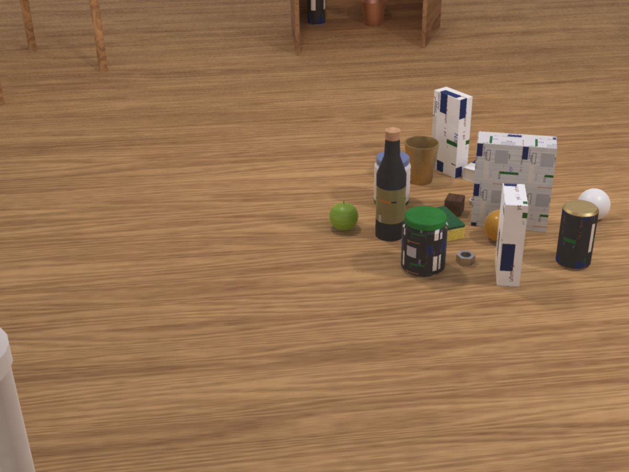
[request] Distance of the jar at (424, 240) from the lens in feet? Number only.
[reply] 5.3
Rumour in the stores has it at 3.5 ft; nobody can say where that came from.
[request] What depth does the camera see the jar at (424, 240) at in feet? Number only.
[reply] 5.3
